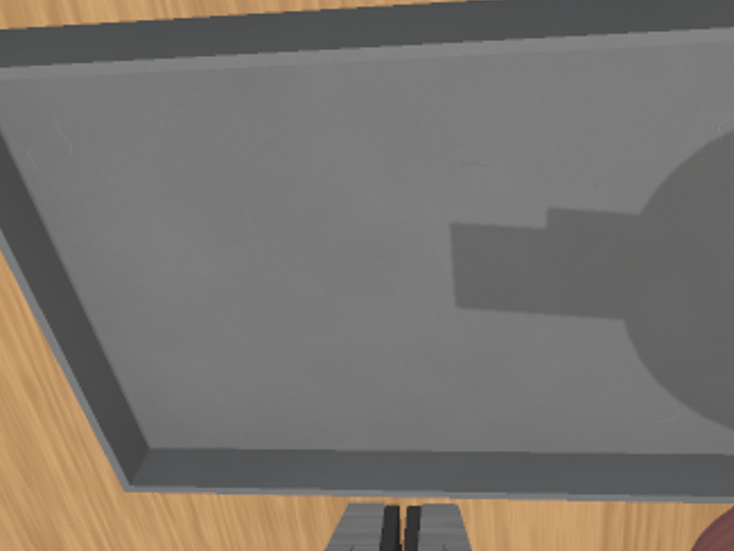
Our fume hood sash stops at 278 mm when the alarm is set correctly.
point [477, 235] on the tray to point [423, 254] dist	12 mm
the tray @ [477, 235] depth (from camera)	215 mm
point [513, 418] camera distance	244 mm
